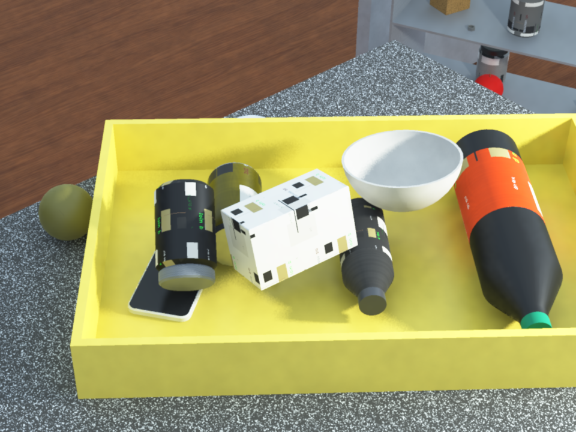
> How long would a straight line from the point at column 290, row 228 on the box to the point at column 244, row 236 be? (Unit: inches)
1.9 inches
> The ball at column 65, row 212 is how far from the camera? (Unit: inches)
50.2 inches
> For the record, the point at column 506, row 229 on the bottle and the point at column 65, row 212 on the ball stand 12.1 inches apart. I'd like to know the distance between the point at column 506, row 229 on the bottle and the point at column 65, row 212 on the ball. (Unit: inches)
12.1 inches
